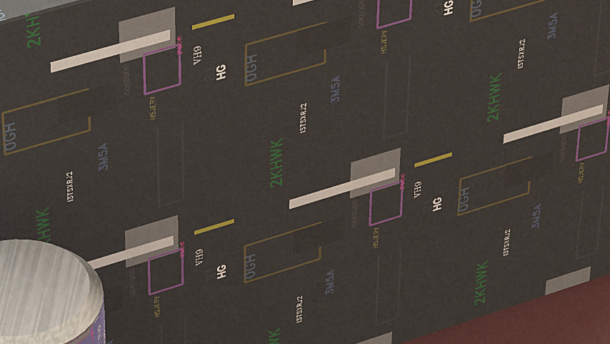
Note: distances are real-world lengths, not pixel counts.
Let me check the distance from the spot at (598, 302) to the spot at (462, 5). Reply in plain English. 159 mm
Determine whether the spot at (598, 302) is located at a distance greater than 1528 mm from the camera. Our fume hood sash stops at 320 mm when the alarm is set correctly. no
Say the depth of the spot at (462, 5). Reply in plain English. 957 mm from the camera.
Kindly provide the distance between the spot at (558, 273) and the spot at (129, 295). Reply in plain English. Straight line: 183 mm.
